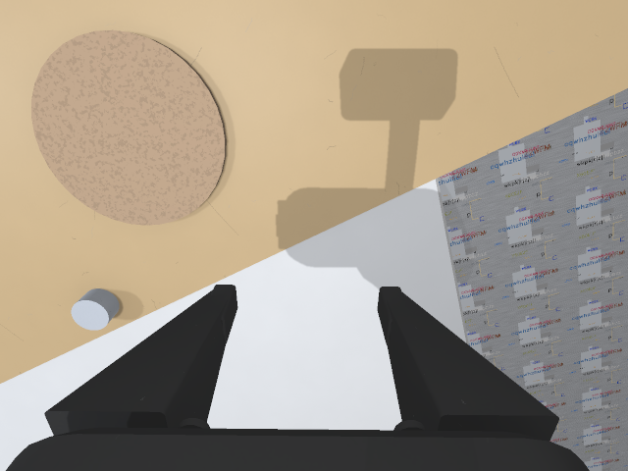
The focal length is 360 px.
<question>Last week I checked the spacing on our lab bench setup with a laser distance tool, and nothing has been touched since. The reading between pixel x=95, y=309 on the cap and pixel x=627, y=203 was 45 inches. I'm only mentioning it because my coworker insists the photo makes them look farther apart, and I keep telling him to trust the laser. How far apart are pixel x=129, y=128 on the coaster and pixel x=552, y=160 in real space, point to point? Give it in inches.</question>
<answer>37.4 inches</answer>
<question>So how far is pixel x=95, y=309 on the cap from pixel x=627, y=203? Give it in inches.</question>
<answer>45 inches</answer>
